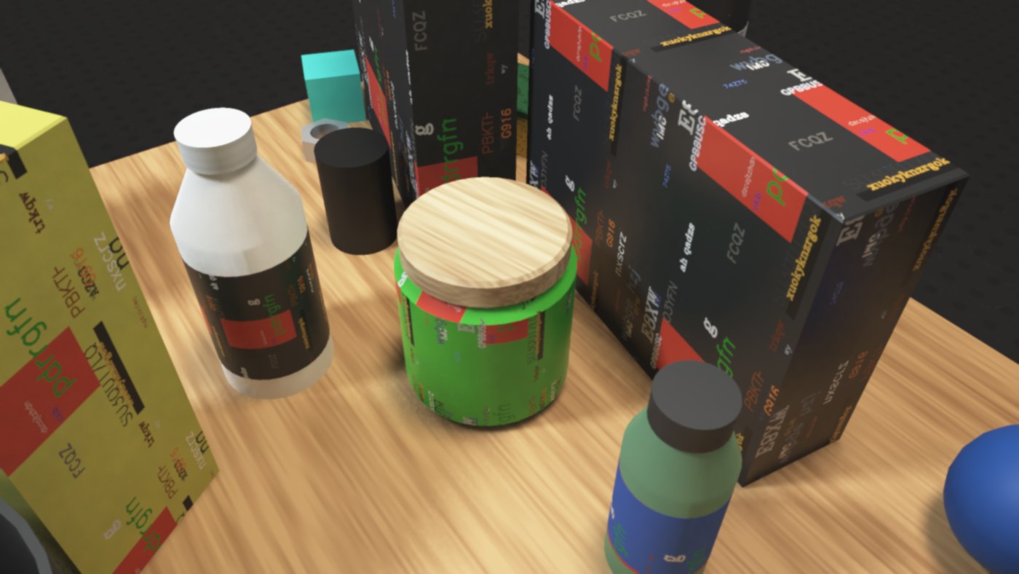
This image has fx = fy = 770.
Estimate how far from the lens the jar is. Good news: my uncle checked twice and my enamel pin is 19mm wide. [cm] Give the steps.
Real size: about 7.8 cm
Edge pixels: (397, 301), (573, 301)
Apparent size = 573 - 397 = 176 px
Depth = focal length * real size / apparent size = 770 * 7.8 / 176 = 34.1 cm
